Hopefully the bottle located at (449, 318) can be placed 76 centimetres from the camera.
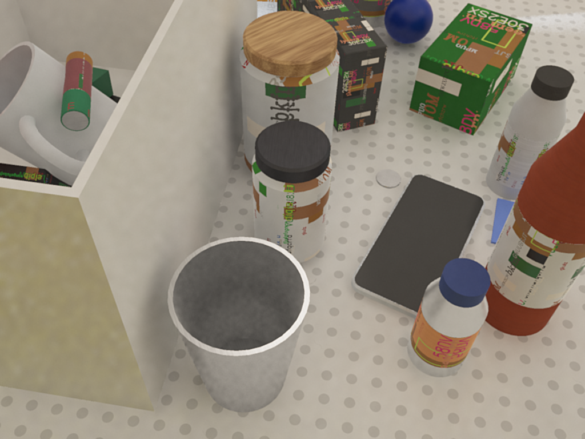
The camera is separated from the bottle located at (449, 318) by 39 centimetres.
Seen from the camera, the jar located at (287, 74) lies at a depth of 47 centimetres.
